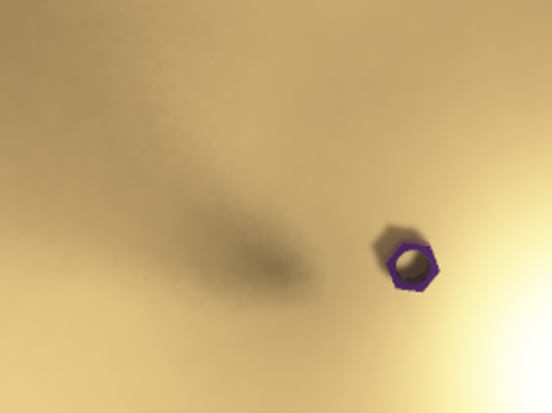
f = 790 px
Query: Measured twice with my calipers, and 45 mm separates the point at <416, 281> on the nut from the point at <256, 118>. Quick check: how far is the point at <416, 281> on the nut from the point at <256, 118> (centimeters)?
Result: 4.5cm
